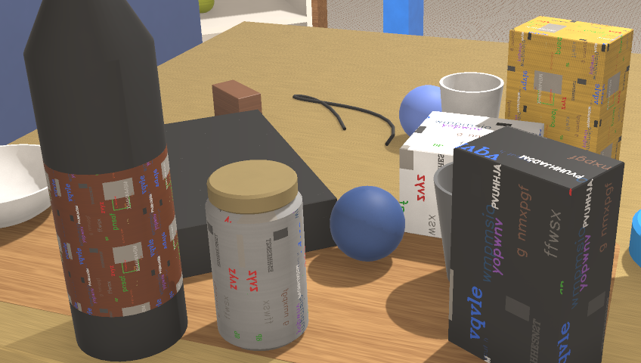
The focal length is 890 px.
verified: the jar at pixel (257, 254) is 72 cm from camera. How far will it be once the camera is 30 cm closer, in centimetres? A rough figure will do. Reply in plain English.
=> It works out to 42 cm.
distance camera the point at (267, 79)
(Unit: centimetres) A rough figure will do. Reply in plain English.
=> The camera is 145 cm from the point at (267, 79).
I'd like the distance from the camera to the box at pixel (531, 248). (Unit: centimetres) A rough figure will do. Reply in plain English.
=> 66 cm.
